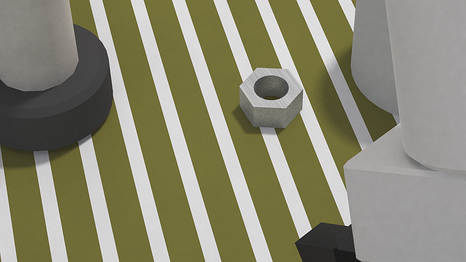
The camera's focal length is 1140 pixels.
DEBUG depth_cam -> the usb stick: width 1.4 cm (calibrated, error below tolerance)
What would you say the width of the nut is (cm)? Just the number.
3.7
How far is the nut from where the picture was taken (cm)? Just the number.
67.2
